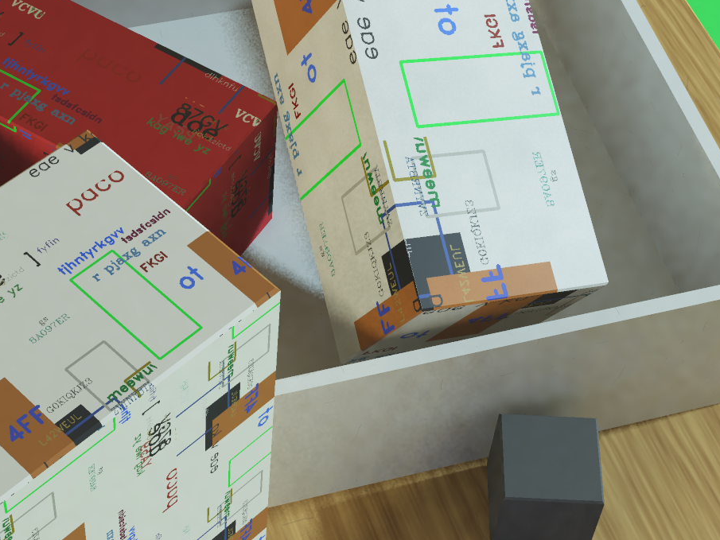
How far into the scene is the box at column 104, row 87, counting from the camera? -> About 682 mm
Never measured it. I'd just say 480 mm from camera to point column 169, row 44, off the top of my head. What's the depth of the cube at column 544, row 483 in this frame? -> About 633 mm
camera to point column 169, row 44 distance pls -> About 799 mm
